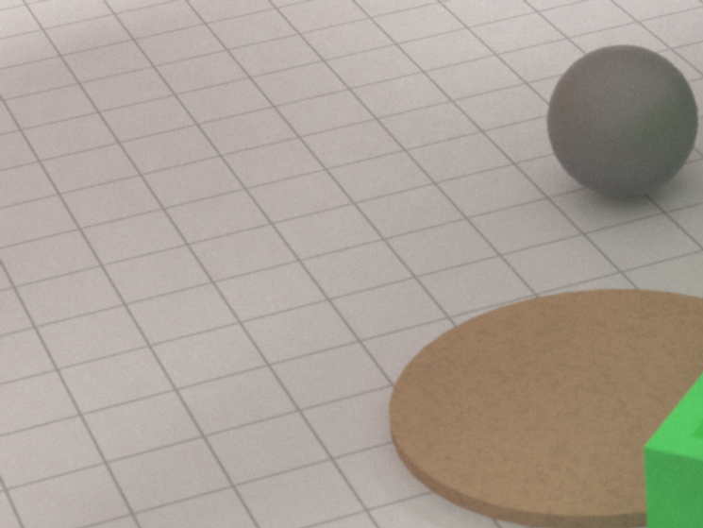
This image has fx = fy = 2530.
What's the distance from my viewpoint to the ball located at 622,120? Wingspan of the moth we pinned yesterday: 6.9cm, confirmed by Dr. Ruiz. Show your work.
Physical size ≈ 3.9 cm
Opposite edges: (565, 71), (678, 170)
Size in pixels = √((678 − 565)² + (170 − 71)²) = 150 px
Distance from the camera = focal length × physical size ÷ size in pixels = 2530 × 3.9 ÷ 150 = 65.8 cm
